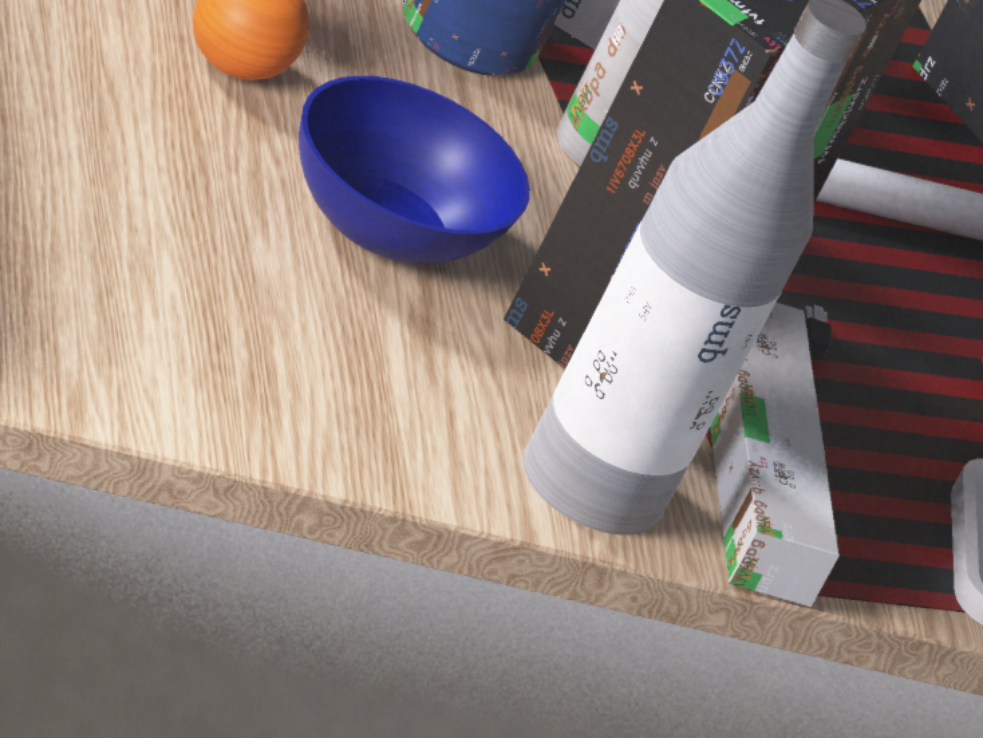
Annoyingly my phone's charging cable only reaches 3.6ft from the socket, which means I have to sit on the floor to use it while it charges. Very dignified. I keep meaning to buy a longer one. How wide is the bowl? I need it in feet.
Approximately 0.4ft.
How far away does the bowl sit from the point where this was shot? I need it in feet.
Approximately 11ft.
